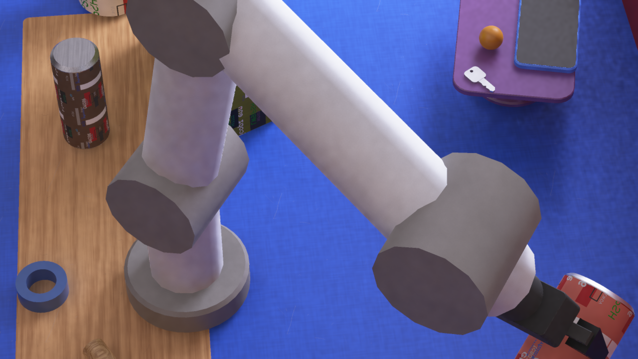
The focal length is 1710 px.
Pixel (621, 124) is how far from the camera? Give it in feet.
6.4 ft
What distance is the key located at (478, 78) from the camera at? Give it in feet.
6.2 ft
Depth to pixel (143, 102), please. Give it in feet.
6.5 ft
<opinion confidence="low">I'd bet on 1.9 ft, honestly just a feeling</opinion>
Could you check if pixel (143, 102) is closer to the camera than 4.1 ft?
nope
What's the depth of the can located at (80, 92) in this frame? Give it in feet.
6.1 ft
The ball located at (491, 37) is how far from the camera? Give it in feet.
6.2 ft
